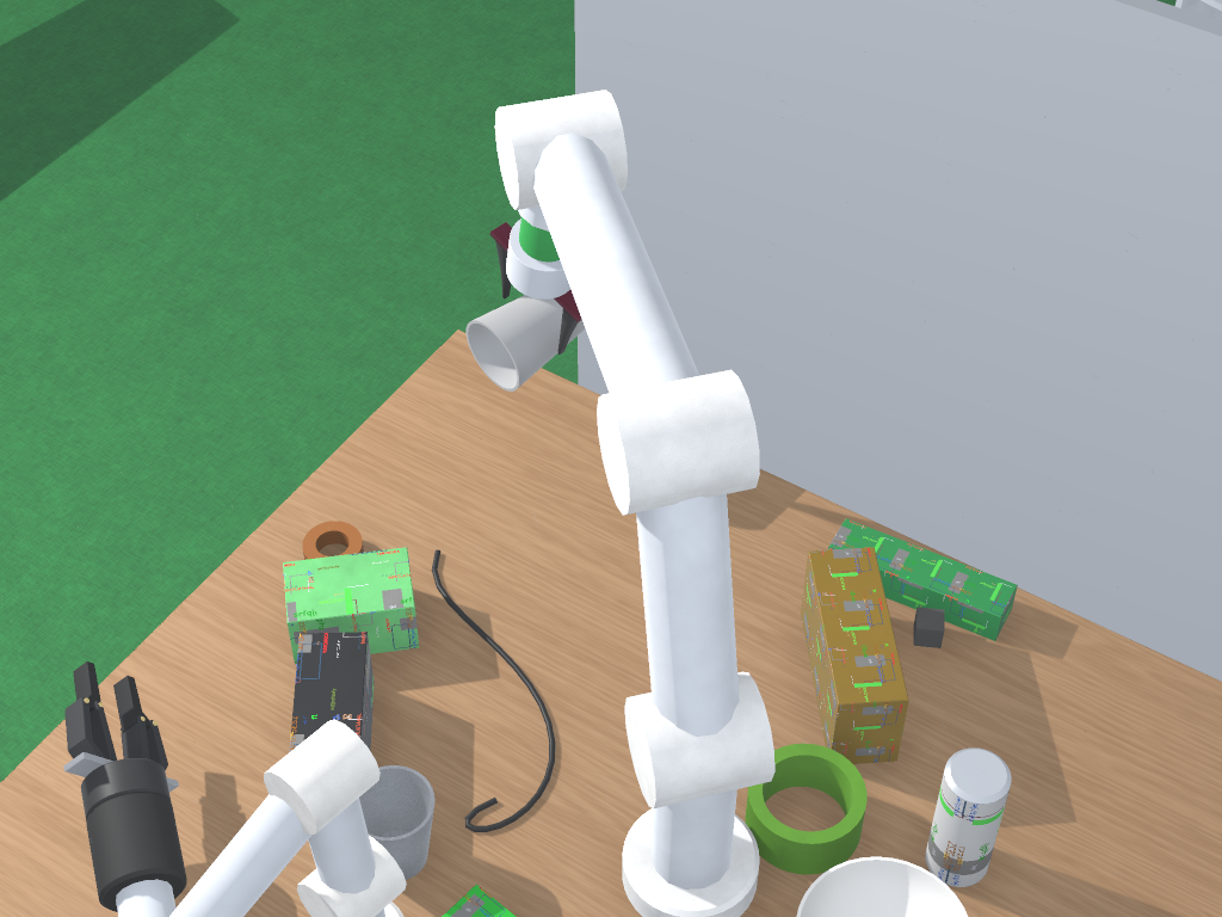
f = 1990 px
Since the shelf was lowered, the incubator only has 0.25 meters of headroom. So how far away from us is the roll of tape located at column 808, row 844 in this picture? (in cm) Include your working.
True size ≈ 9.7 cm
Opposite edges: (748, 798), (863, 819)
Apparent size = √((863 − 748)² + (819 − 798)²) = 117 px
Depth = focal length × true size / apparent size = 1990 × 9.7 / 117 = 165.0 cm
